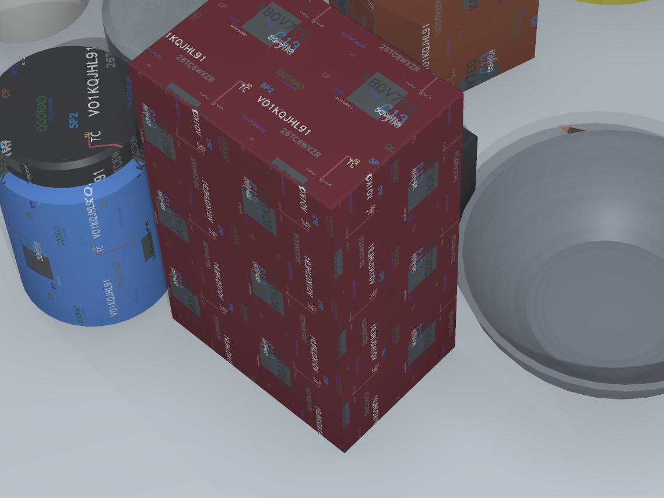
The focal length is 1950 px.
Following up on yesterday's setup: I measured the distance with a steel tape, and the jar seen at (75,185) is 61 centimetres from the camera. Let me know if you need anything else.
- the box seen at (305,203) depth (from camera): 54.3 centimetres
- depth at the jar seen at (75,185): 61 centimetres
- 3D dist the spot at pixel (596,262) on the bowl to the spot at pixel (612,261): 0.6 centimetres
